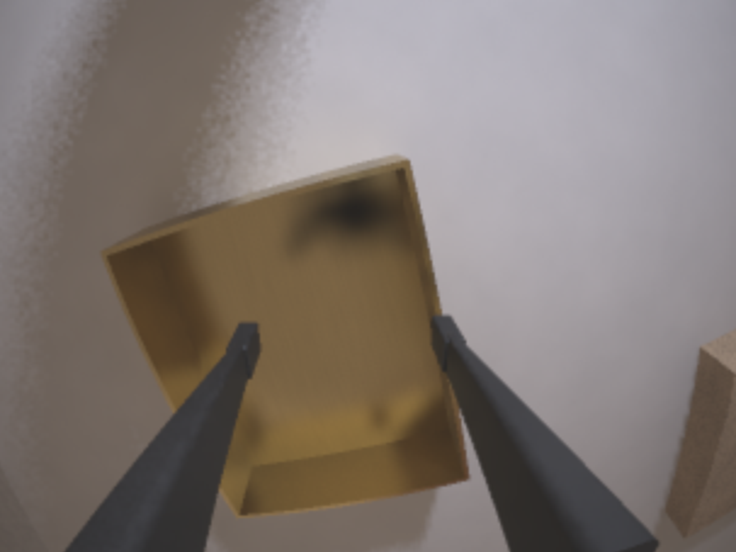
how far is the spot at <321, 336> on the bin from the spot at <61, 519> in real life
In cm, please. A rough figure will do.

38 centimeters.

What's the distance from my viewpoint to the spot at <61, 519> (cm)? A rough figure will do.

32 centimeters.

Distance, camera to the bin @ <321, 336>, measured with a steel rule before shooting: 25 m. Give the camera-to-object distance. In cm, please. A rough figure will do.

About 25 centimeters, going by the photo. Is 25 m a typo?

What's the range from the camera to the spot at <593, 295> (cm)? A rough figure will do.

25 centimeters.

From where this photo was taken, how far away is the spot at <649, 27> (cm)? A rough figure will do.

19 centimeters.

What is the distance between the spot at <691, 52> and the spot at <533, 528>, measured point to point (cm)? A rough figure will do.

30 centimeters.

